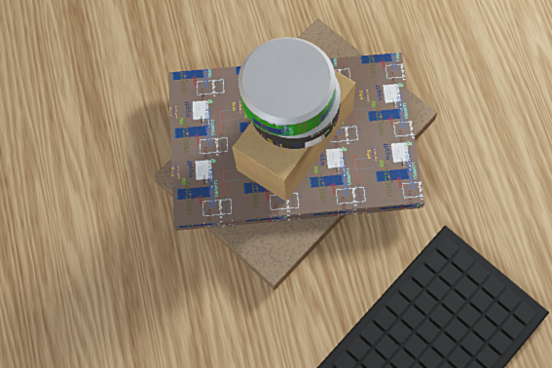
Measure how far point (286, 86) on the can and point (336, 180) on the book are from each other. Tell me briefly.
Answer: Approximately 14.5 centimeters.
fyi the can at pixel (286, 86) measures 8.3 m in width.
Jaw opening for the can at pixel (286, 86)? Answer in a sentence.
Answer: Roughly 8.3 centimeters. The 8.3 m figure must have the wrong number or unit.
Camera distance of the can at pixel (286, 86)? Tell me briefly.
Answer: Approximately 74.9 centimeters.
